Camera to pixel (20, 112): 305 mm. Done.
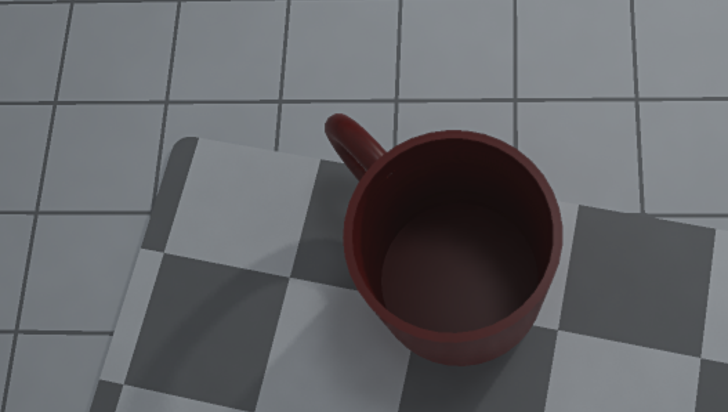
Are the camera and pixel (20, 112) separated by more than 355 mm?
nope
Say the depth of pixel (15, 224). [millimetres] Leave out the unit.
291
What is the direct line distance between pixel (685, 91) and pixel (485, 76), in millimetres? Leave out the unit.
73
